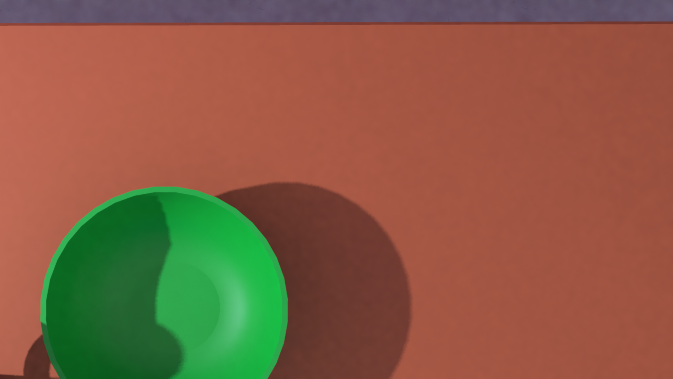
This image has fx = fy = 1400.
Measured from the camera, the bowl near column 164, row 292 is 79.7 centimetres away.
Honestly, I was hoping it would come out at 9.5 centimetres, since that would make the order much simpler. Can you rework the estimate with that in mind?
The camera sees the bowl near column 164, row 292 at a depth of 79.7 centimetres.
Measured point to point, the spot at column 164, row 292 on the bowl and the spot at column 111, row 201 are 7.1 centimetres apart.
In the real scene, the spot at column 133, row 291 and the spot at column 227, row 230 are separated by 6.7 centimetres, point to point.
